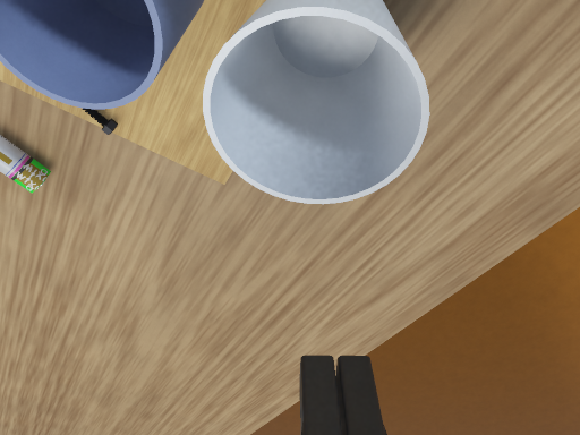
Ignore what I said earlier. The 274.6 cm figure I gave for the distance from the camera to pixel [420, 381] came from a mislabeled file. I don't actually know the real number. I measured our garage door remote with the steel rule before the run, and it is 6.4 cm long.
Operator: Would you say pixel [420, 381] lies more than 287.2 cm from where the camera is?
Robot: No
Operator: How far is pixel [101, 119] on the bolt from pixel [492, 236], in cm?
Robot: 29 cm
